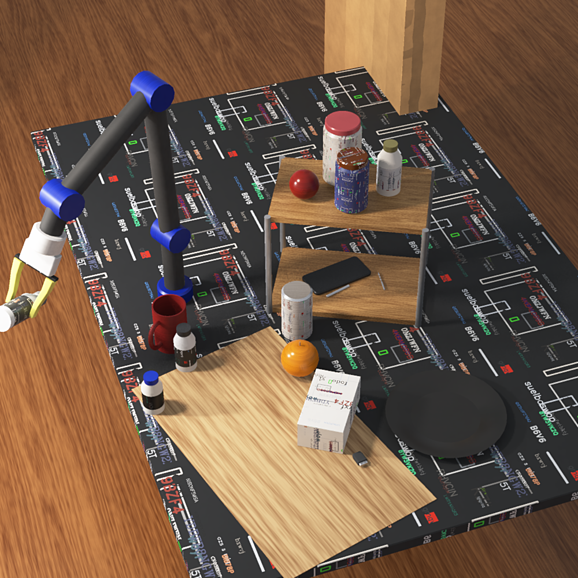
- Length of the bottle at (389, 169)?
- Looks like 0.13 metres.
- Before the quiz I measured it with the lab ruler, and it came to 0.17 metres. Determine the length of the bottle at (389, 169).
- It's 0.17 metres.
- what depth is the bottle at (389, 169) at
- 3.83 metres from the camera.
